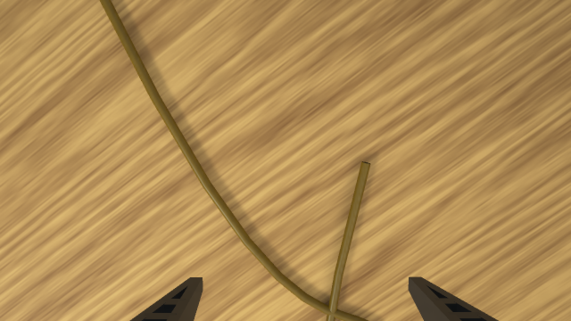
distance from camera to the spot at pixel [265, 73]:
27.3 cm.
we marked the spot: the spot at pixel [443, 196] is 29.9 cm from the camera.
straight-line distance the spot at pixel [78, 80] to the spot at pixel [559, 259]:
38.2 cm.
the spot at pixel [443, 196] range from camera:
29.9 cm.
